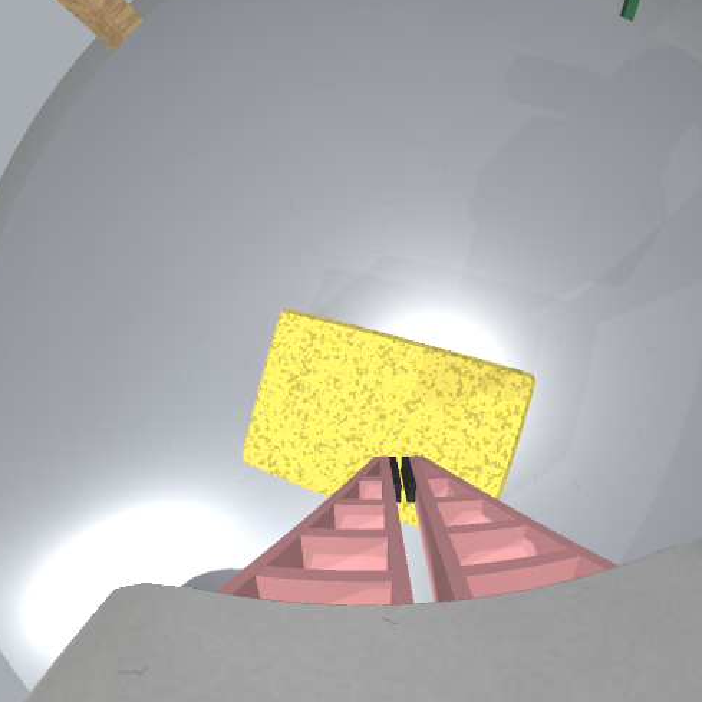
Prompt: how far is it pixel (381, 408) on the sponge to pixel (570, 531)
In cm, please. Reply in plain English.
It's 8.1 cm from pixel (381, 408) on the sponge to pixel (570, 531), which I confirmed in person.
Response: As the crow flies, pixel (381, 408) on the sponge to pixel (570, 531) is 8.1 cm.

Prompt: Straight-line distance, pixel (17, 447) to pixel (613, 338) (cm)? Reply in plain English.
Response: The direct distance between pixel (17, 447) and pixel (613, 338) works out to 35 cm.

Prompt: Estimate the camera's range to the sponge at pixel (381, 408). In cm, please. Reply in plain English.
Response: The sponge at pixel (381, 408) sits 9.6 cm from the camera.

